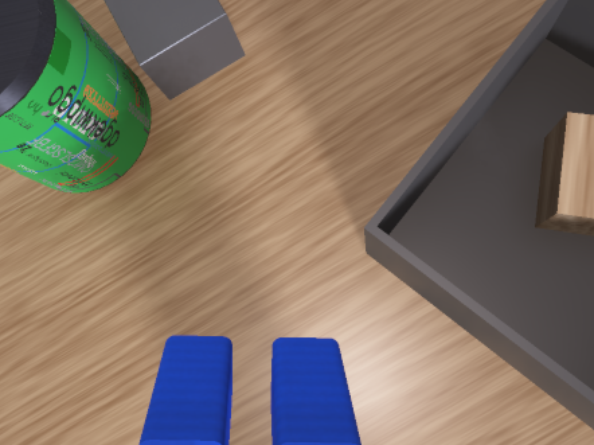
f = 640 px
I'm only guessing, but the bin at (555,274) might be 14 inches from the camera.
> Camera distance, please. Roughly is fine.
approximately 11 inches
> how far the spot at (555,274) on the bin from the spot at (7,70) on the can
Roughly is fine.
approximately 9 inches
